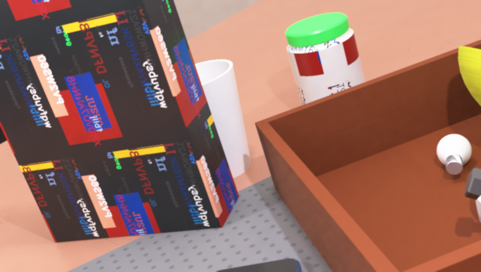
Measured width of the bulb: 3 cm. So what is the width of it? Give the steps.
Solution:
Actual span ~ 3.0 cm (from the question)
So the width is 3.0 cm.
